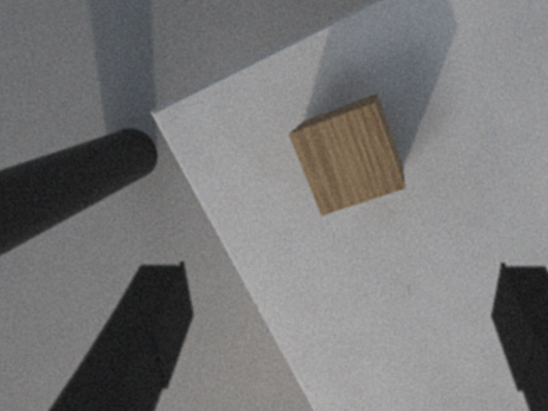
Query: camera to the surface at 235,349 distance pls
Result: Estimated at 102 centimeters.
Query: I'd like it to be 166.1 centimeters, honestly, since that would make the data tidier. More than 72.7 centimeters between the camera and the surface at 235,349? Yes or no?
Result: Yes.
